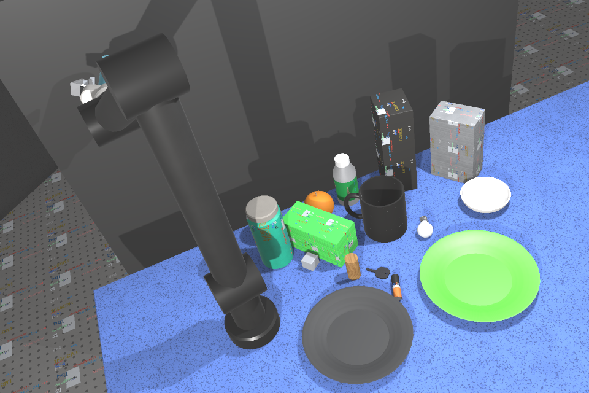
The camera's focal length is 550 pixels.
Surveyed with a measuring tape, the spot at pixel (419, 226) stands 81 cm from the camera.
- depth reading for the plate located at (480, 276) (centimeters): 75
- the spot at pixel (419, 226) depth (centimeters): 81
